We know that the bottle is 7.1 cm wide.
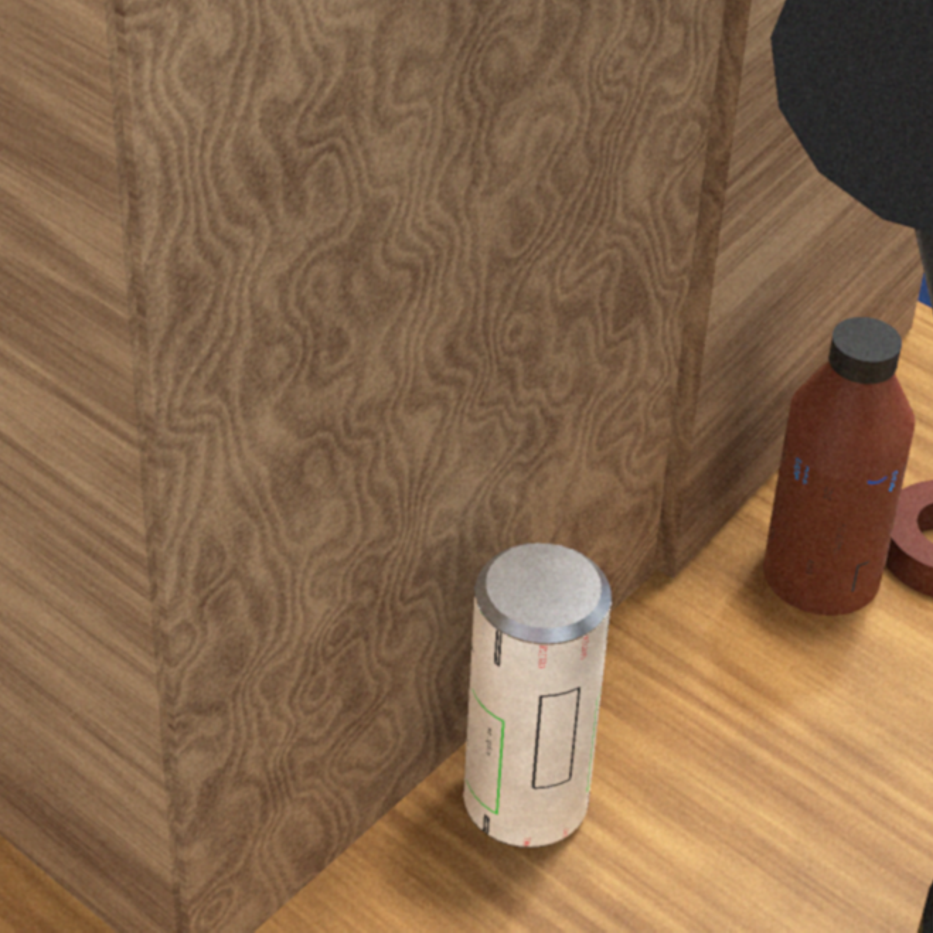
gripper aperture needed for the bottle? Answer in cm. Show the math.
Actual span = 7.1 cm (as stated)
There's nothing to calculate: the width is 7.1 cm.
